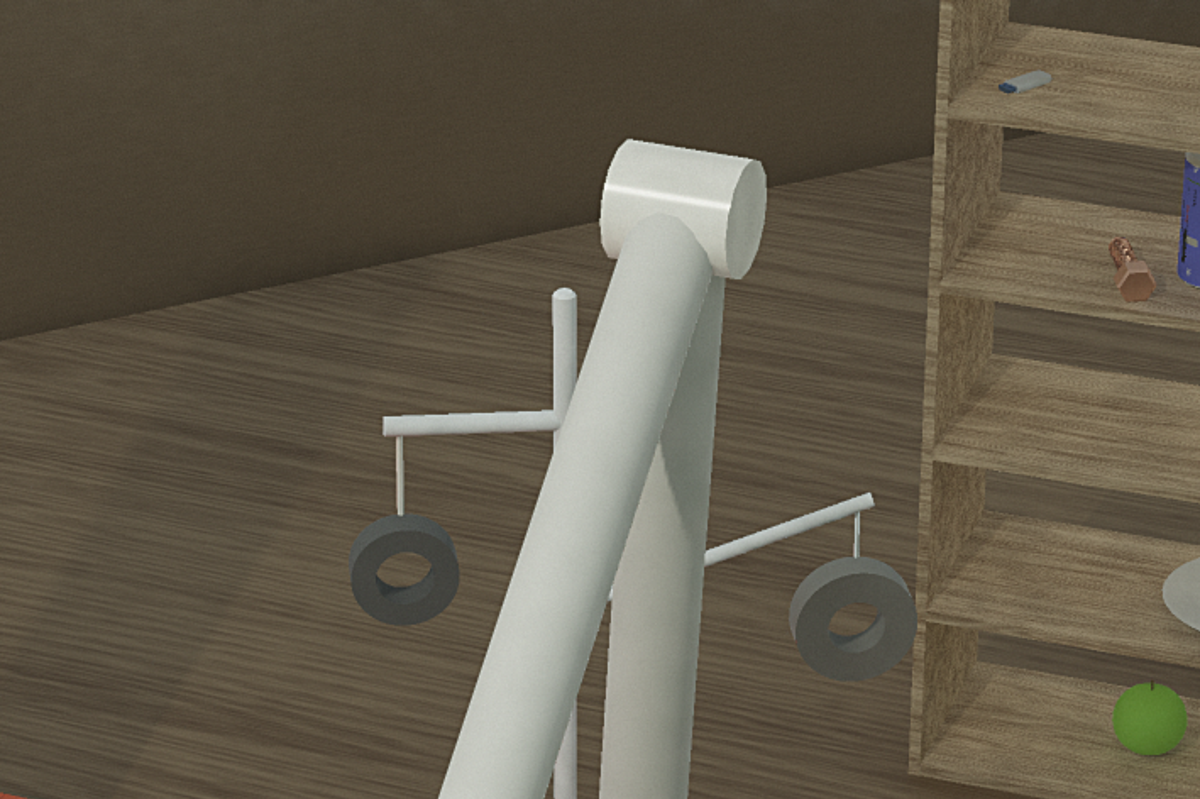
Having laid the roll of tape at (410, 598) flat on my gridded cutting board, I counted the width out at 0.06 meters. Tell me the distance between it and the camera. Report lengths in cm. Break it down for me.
Physical size = 6.0 cm (given)
Edges: (350, 577), (457, 562)
Apparent size = sqrt((457 - 350)^2 + (577 - 562)^2) = 108 px
Focal length: about 4410 px
Distance = focal length * physical size / apparent size = 4410 * 6.0 / 108 = 245.0 cm
